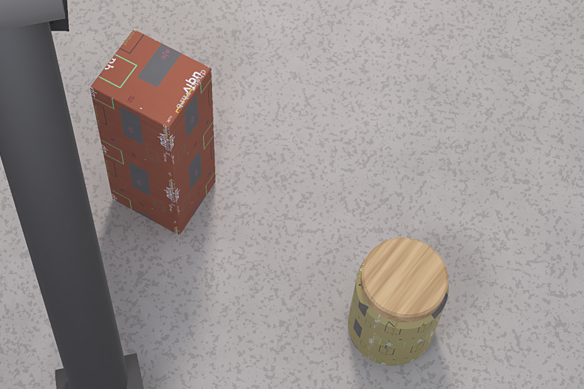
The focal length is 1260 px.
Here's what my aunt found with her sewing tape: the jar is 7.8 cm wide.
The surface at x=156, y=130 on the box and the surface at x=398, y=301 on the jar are 25.2 cm apart.
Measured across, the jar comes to 7.8 cm.
